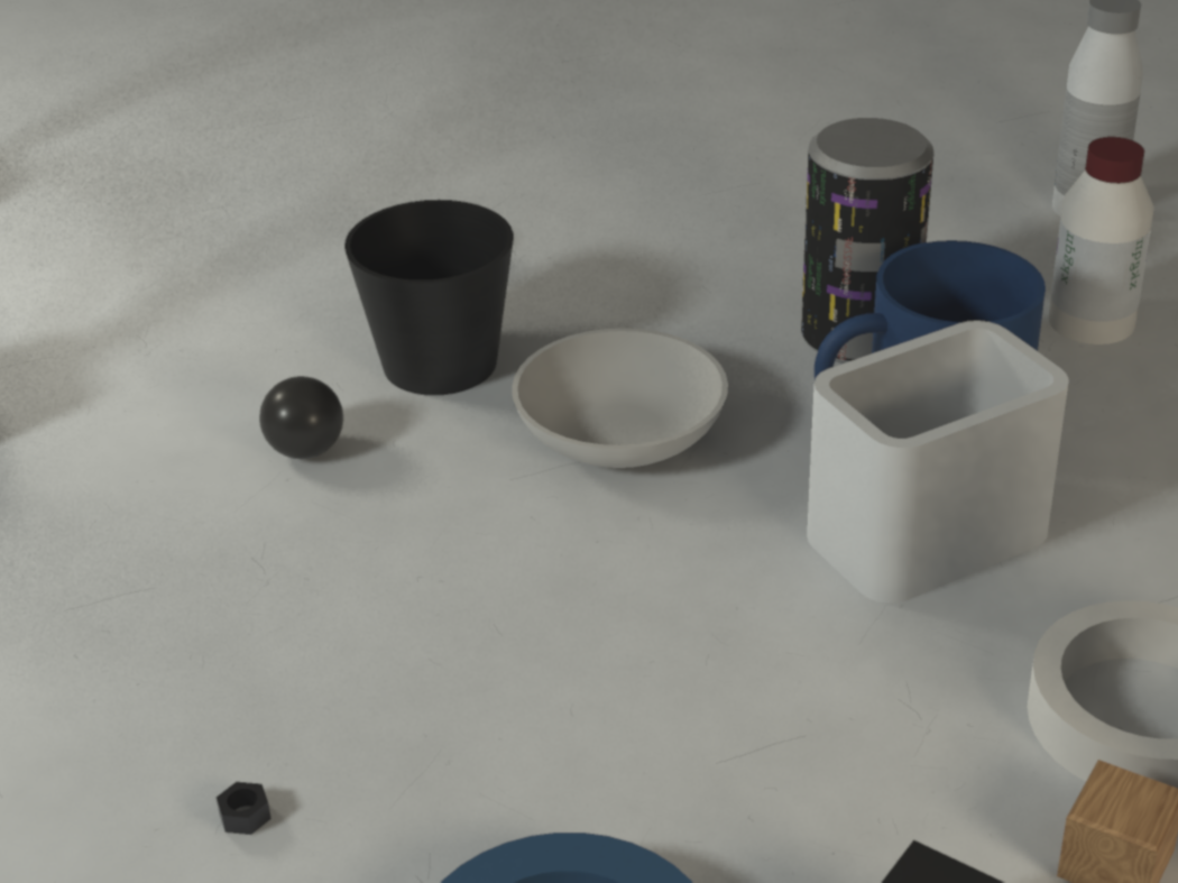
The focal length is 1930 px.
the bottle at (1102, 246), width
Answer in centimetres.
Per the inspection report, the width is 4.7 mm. Roughly 4.7 cm. The 4.7 mm figure must have the wrong number or unit.
